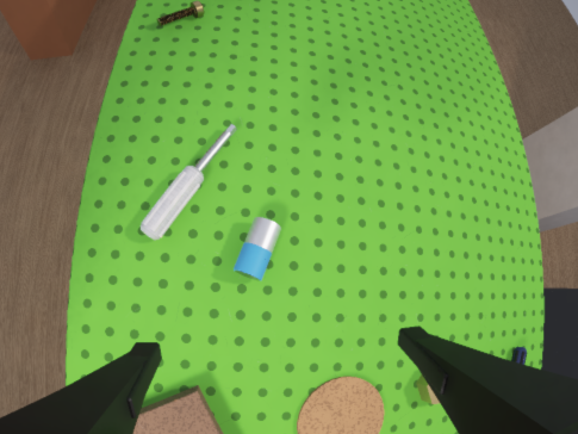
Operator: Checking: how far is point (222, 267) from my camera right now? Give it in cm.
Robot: 29.1
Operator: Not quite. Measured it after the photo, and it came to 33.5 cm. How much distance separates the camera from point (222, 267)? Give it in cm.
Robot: 33.5
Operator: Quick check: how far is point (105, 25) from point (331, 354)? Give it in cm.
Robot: 195.7
